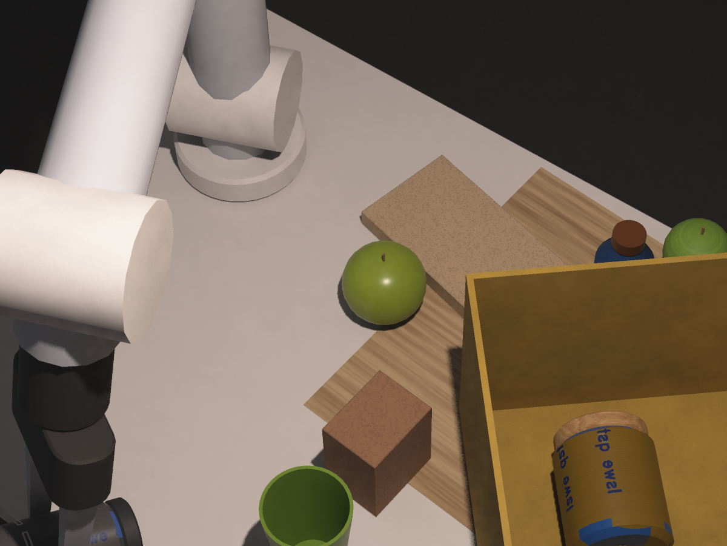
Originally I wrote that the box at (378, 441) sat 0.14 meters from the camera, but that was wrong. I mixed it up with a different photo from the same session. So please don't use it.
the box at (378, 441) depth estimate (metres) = 1.47
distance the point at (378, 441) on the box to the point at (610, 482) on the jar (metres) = 0.2
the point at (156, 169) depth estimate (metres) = 1.75
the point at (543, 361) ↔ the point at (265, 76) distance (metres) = 0.38
